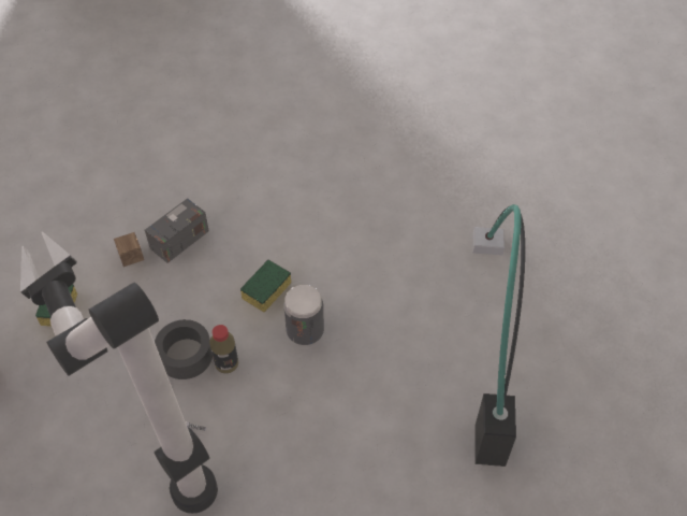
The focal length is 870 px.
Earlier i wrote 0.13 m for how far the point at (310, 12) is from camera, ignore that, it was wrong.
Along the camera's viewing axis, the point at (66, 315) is 1.36 m out.
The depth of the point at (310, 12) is 2.4 m.
